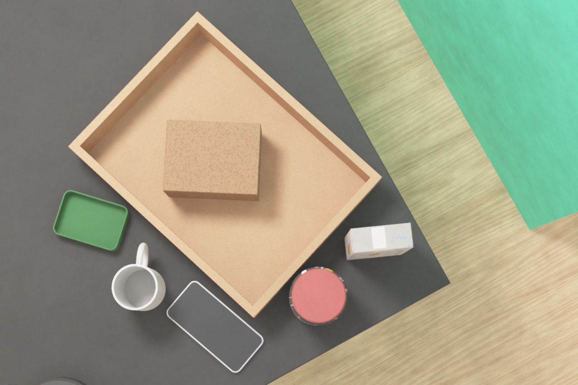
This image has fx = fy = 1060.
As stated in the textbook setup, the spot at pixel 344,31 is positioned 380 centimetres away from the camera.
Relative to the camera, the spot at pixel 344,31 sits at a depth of 380 centimetres.
